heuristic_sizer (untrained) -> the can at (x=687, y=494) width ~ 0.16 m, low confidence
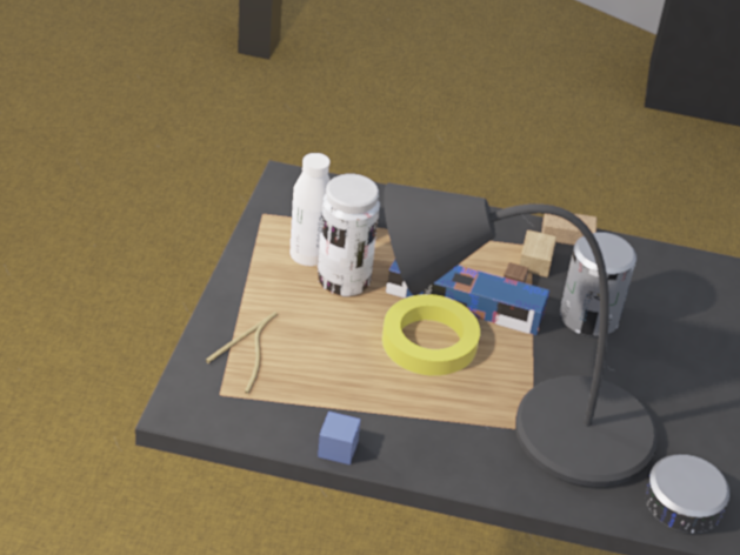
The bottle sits 1.66 m from the camera.
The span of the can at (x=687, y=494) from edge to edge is 0.08 m.
